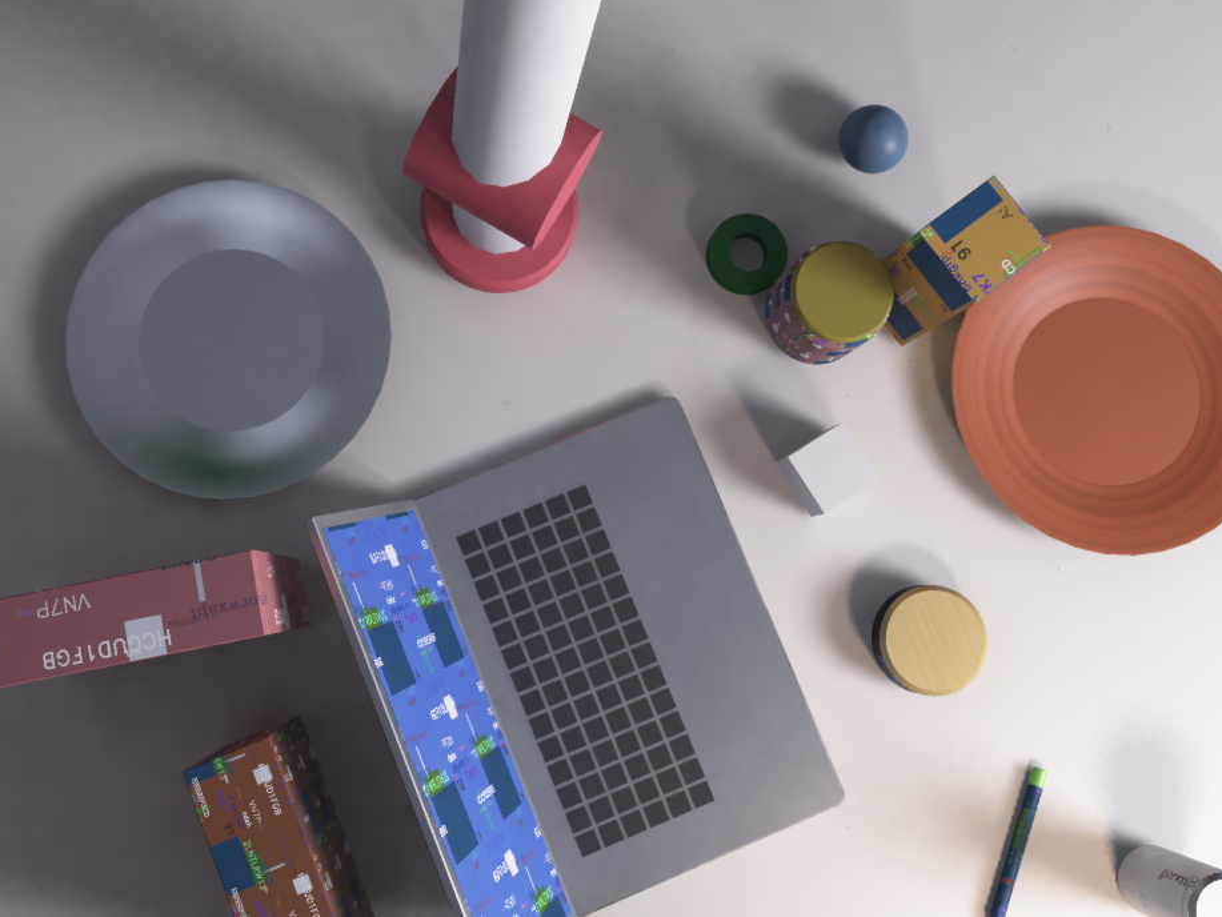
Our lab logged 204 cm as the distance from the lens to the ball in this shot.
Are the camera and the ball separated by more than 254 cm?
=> no
